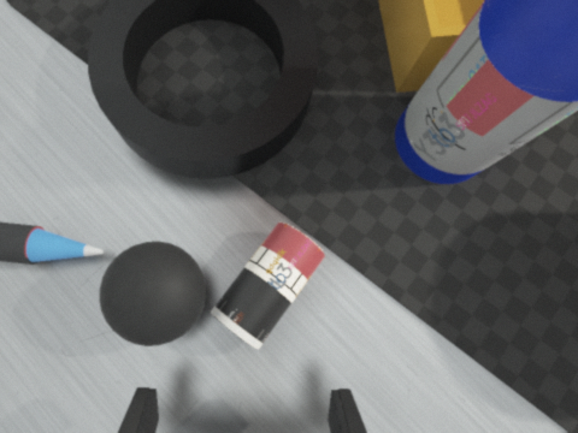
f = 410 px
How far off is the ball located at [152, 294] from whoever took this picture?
145 mm
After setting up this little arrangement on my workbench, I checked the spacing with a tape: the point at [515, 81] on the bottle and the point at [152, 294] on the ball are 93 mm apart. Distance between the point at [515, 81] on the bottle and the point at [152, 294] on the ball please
93 mm
